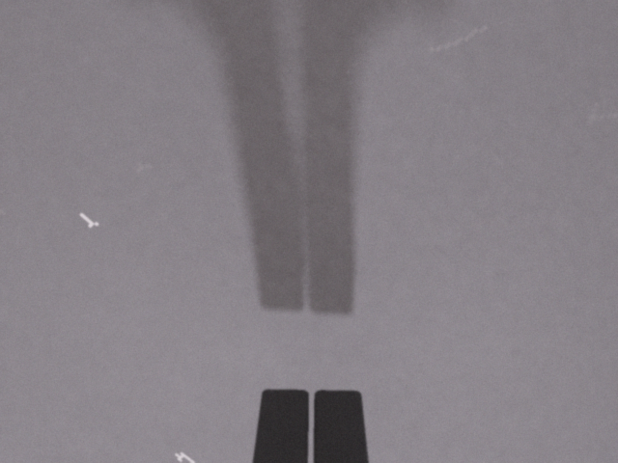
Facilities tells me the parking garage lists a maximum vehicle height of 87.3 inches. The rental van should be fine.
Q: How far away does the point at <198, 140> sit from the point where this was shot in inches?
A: 3.9 inches
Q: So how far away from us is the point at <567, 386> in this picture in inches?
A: 4.6 inches
